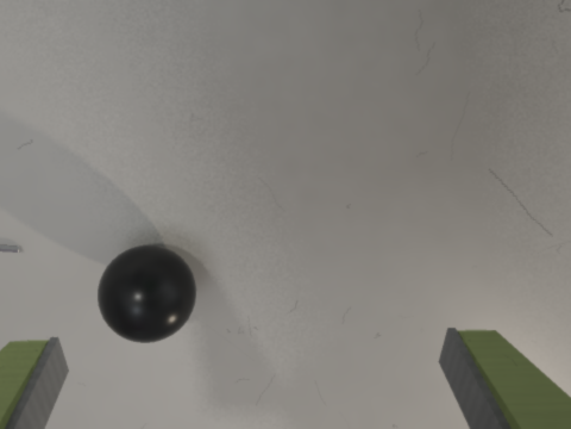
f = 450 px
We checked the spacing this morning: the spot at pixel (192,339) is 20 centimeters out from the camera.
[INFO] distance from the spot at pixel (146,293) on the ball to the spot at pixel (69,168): 5.1 centimeters
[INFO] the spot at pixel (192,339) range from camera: 20 centimeters
